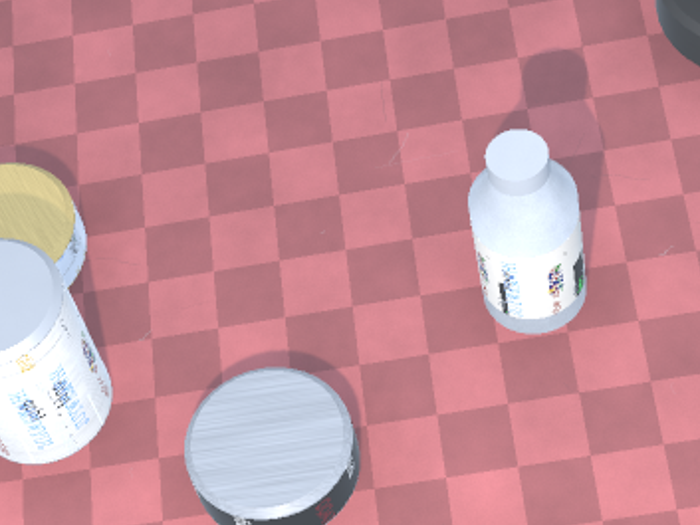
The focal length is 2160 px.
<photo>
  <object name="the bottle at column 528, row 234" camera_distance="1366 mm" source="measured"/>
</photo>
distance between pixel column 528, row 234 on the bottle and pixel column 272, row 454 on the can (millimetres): 216
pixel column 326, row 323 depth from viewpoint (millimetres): 1490
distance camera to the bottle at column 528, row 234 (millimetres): 1366
